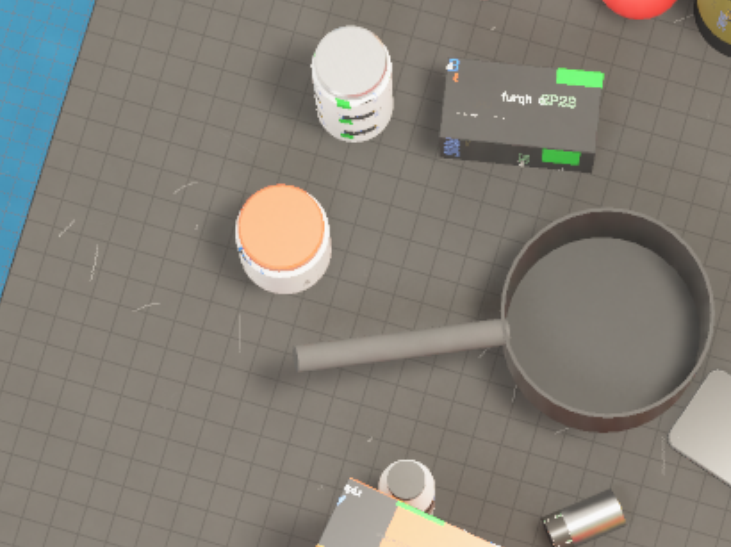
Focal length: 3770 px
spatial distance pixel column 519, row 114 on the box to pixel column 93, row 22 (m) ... 0.37
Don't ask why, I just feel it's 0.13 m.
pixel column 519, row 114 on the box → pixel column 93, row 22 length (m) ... 0.37
